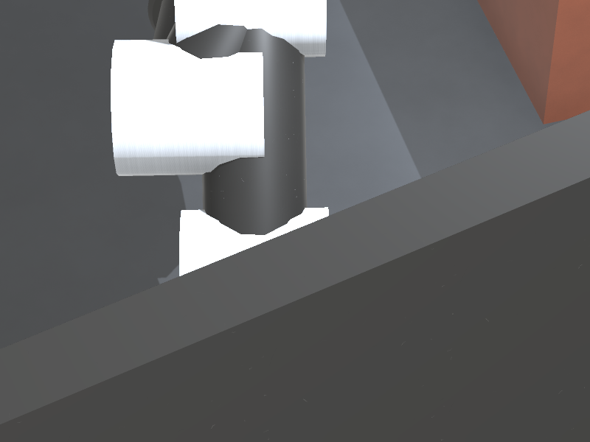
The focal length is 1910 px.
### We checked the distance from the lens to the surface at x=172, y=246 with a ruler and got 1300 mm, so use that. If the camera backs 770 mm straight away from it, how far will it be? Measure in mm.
2070

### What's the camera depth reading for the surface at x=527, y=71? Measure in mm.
1389

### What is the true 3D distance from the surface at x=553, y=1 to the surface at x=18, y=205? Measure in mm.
395

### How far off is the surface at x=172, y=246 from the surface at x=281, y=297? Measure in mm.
840

